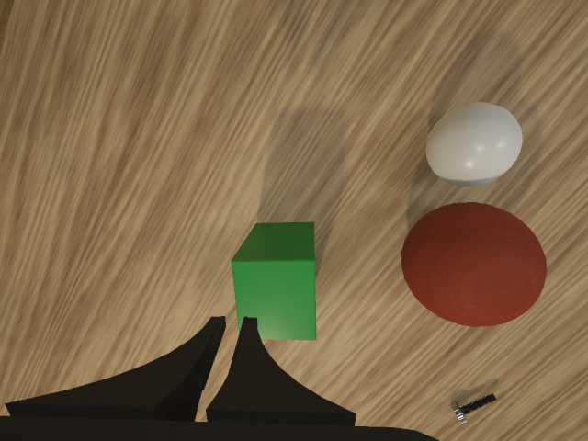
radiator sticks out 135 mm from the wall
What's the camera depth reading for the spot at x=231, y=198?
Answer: Estimated at 189 mm.
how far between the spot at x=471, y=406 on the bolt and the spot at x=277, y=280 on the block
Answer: It's about 199 mm.
